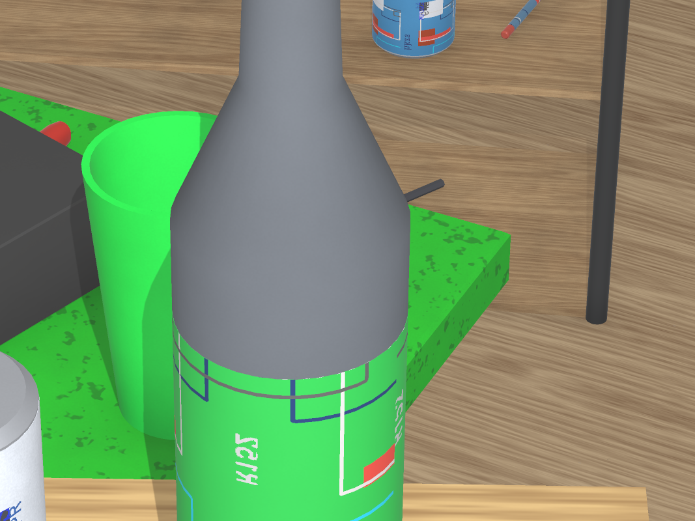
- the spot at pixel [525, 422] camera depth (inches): 100
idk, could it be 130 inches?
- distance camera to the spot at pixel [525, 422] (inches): 100
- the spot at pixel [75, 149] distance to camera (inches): 55
